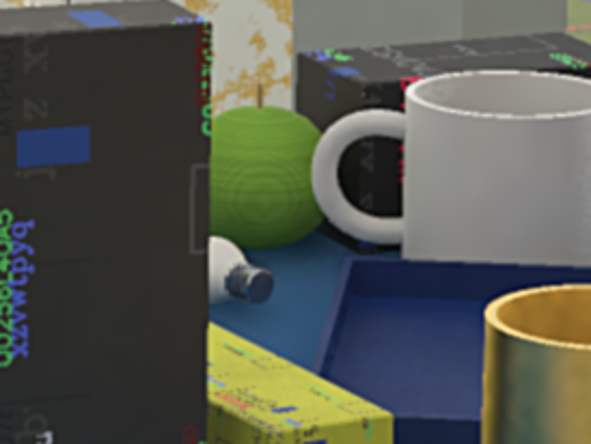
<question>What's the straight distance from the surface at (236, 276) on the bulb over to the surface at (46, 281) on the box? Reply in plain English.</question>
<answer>The segment joining the surface at (236, 276) on the bulb and the surface at (46, 281) on the box has a length of 0.31 m.</answer>
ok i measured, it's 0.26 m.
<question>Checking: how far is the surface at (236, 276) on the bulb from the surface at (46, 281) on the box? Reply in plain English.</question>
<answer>A straight line from the surface at (236, 276) on the bulb to the surface at (46, 281) on the box would be 0.26 m long.</answer>
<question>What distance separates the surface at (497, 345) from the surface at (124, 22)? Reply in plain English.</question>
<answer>The surface at (497, 345) and the surface at (124, 22) are 0.13 m apart.</answer>
